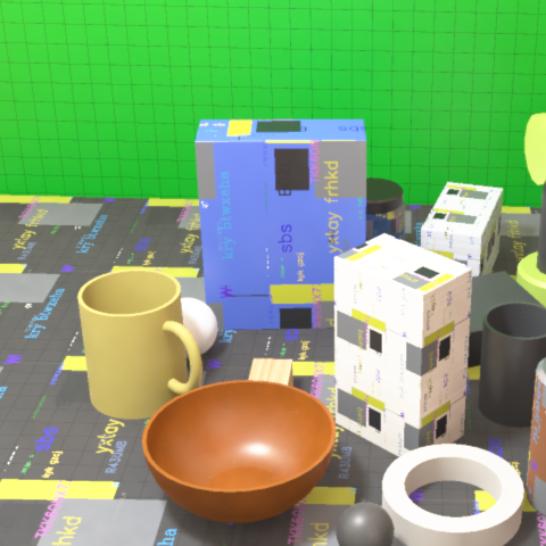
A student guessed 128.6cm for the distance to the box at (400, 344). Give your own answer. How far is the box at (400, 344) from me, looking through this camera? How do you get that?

True span ≈ 11.2 cm
Edge pixels: (334, 345), (468, 345)
Span in the image = 468 − 334 = 134 px
Focal length ≈ 1140 px
Depth = focal length × true span ÷ span in the image = 1140 × 11.2 ÷ 134 = 95.3 cm
